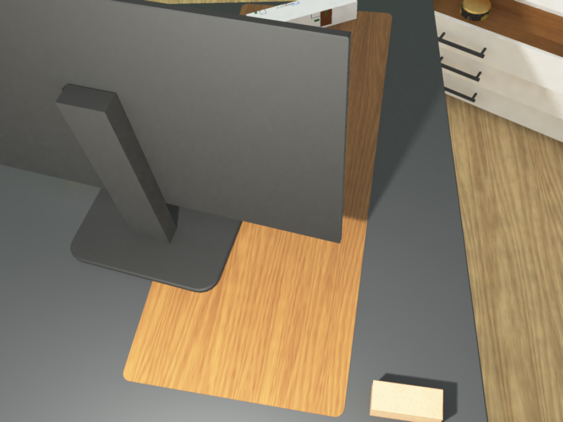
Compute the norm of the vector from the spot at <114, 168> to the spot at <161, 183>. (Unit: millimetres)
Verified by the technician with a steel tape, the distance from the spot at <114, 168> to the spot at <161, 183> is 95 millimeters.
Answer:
95 millimeters
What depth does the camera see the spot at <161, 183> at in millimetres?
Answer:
942 millimeters
